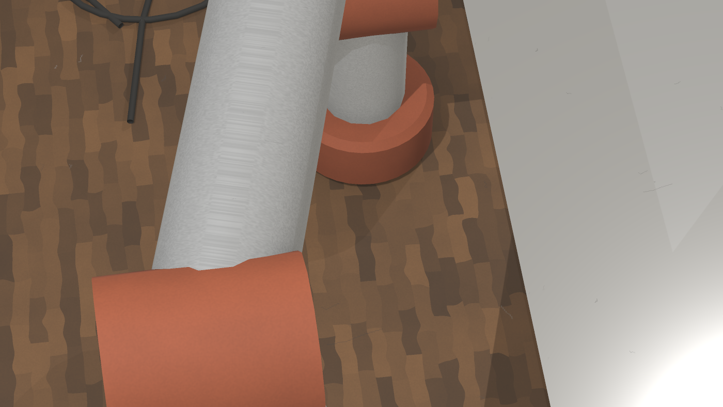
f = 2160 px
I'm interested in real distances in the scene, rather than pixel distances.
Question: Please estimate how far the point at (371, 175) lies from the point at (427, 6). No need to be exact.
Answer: Roughly 0.12 meters in a straight line.

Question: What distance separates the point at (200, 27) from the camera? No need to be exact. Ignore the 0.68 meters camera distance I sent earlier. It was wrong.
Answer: 1.21 meters, roughly.

